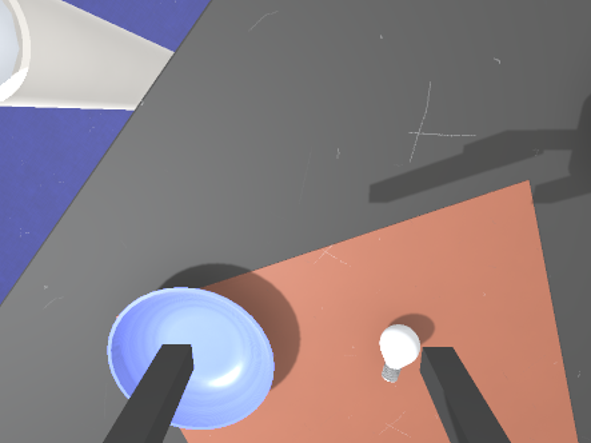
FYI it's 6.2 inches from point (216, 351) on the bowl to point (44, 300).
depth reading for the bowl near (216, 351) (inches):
12.6
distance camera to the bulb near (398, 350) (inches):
11.1
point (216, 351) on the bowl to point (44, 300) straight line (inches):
6.2
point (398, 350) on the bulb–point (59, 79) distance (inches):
13.2
